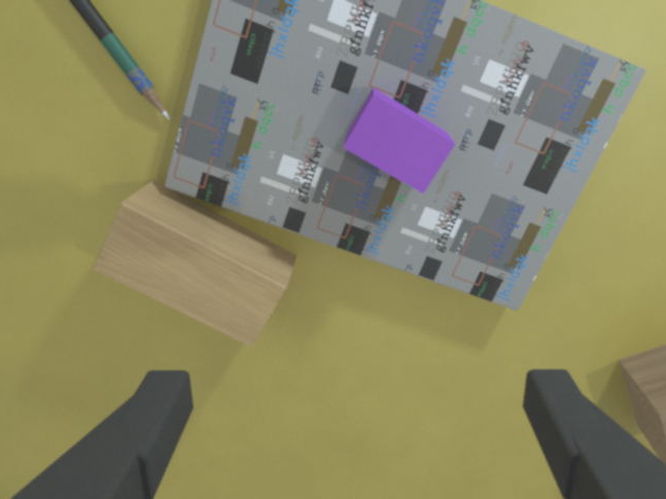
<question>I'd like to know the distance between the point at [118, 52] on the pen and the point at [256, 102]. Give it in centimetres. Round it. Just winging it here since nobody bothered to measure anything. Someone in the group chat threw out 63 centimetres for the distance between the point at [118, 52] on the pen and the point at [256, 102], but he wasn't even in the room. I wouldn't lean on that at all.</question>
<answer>8</answer>
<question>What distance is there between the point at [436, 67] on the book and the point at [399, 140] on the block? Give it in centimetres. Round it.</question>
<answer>5</answer>
